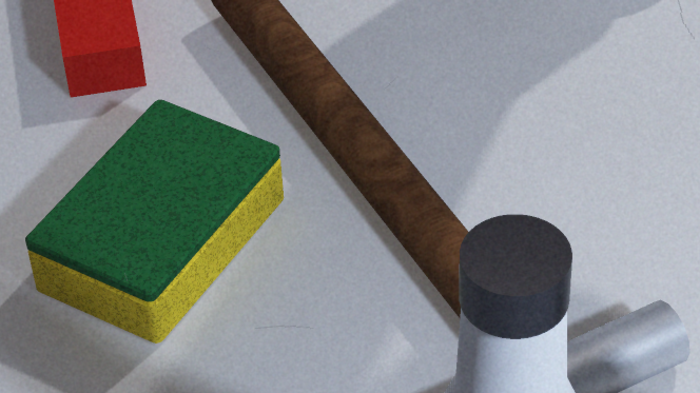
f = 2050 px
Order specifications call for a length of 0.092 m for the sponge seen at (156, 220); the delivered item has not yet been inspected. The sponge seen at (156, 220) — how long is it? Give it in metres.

It comes to about 0.102 m.

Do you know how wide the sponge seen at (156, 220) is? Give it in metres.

It measures about 0.07 m.

